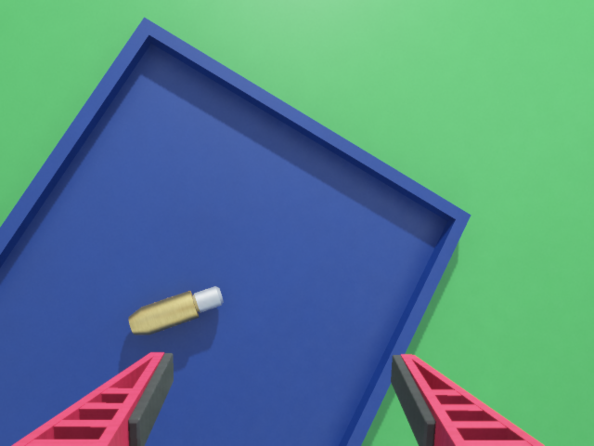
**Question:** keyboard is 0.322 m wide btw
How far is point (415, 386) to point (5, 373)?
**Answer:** 0.204 m.

